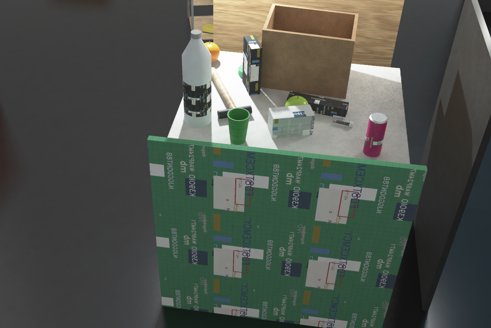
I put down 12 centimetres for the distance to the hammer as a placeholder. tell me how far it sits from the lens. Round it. That's 206 centimetres.
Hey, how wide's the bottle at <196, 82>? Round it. About 9 centimetres across.
